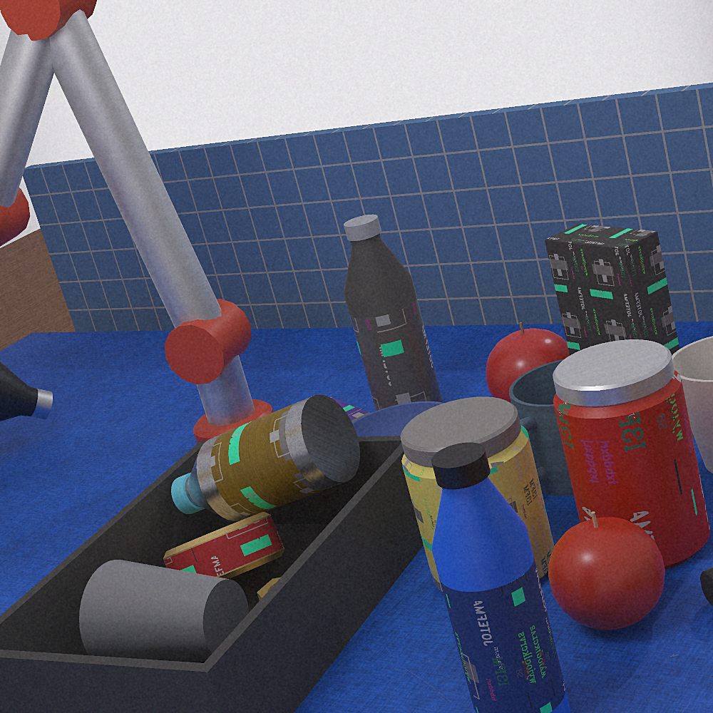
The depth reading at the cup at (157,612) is 0.94 m.
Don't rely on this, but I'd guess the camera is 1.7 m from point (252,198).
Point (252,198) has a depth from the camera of 1.69 m.
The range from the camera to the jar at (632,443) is 0.91 m.
